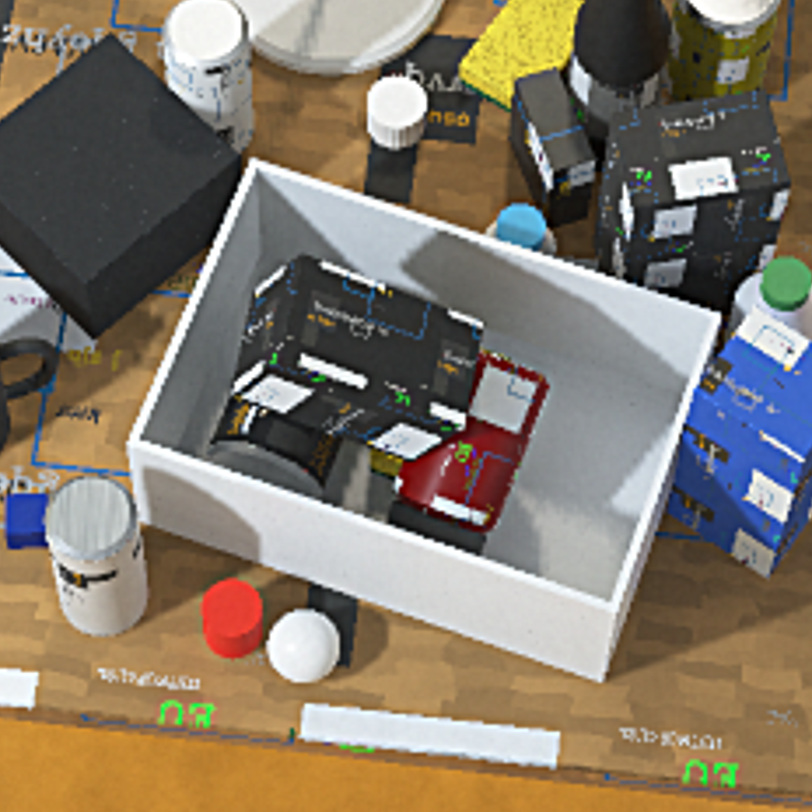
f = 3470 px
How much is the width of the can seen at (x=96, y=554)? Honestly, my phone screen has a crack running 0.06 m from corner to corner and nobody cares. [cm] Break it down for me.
Depth ≈ 198.0 cm
Endpoints: (52, 564), (141, 546)
Size in pixels = sqrt((141 - 52)^2 + (564 - 546)^2) = 91 px
Physical size = depth * size in pixels / focal length = 198.0 * 91 / 3470 = 5.2 cm
